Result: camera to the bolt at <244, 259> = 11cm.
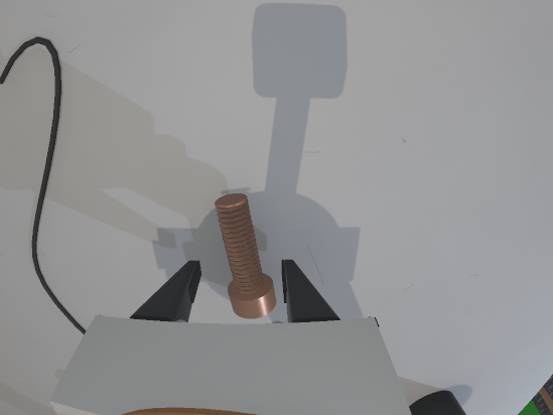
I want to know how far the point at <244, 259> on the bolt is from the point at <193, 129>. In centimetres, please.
5.1
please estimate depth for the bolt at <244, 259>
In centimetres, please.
11
